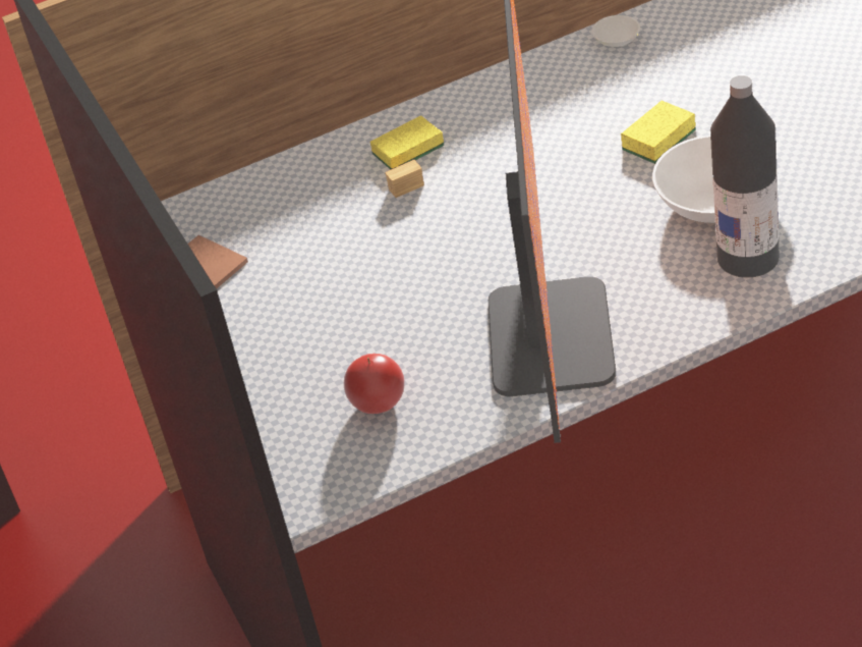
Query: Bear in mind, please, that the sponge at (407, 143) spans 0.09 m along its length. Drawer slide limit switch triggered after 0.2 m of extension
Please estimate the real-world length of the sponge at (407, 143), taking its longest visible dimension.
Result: 0.09 m
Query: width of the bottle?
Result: roughly 0.07 m
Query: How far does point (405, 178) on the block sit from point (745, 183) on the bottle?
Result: roughly 0.5 m
